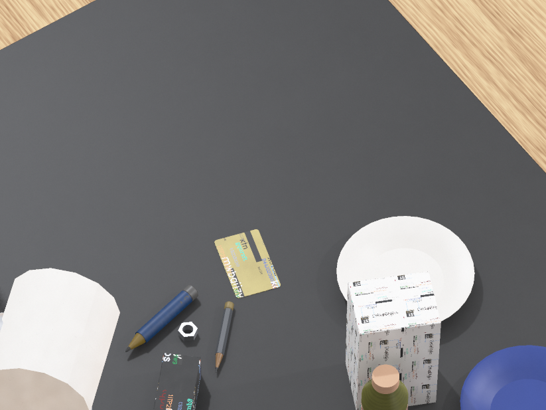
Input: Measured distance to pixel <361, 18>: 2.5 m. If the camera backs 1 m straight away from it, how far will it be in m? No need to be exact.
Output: That comes to 3.5 m.
